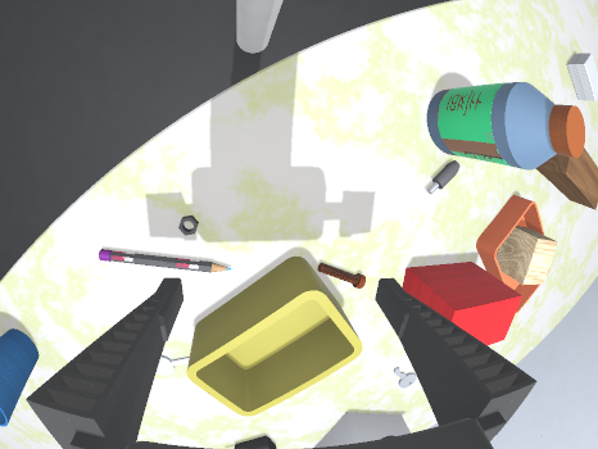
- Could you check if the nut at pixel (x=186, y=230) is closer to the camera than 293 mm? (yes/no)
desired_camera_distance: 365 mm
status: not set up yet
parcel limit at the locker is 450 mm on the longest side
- Yes.
